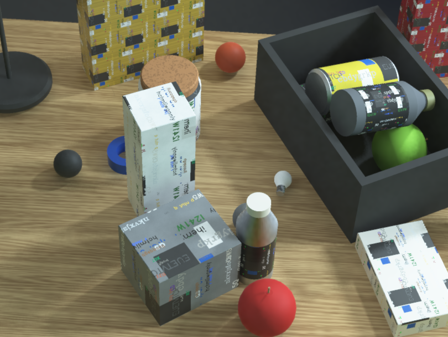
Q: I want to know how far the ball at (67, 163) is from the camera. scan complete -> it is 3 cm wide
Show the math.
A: Actual size: about 3.0 cm, as given
Edges: (57, 173), (77, 153)
Size in pixels = sqrt((77 - 57)^2 + (173 - 153)^2) = 28 px
Focal length: about 1070 px
Depth = focal length * actual size / size in pixels = 1070 * 3.0 / 28 = 114.6 cm
